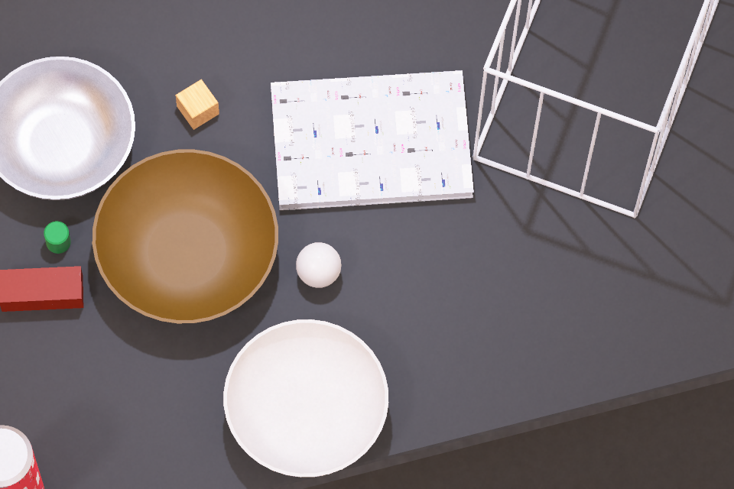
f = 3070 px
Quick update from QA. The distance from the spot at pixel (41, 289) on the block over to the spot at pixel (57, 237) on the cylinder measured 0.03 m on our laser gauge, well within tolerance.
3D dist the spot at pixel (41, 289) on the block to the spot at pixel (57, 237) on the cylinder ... 0.03 m
